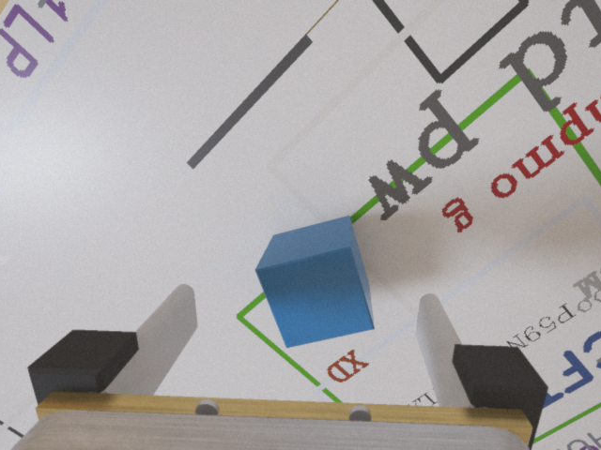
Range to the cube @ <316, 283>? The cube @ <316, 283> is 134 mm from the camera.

134 mm

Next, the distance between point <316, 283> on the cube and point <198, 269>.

Roughly 74 mm

